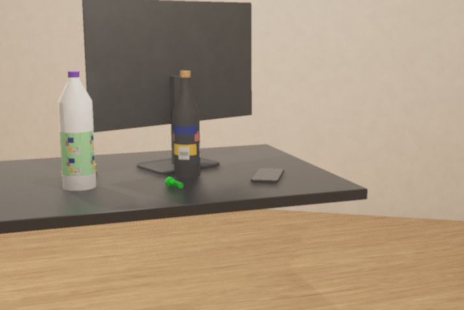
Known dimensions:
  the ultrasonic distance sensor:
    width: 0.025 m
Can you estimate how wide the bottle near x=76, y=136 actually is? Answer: 0.09 m
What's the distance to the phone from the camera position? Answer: 1.88 m
